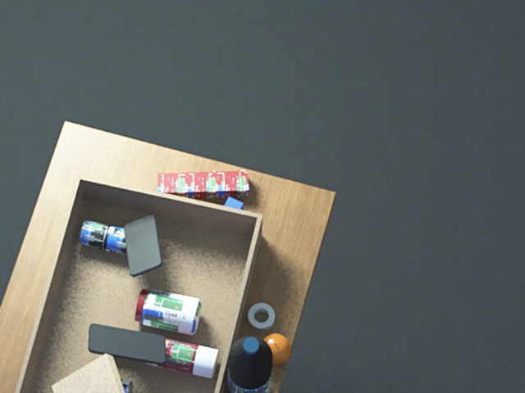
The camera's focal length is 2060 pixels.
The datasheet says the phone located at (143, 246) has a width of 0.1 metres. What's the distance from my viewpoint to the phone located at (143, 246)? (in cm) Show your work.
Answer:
True size ≈ 10.0 cm (given)
Edges: (126, 248), (158, 243)
Size in pixels = √((158 − 126)² + (248 − 243)²) = 32 px
Distance = focal length × true size / size in pixels = 2060 × 10.0 / 32 = 643.8 cm
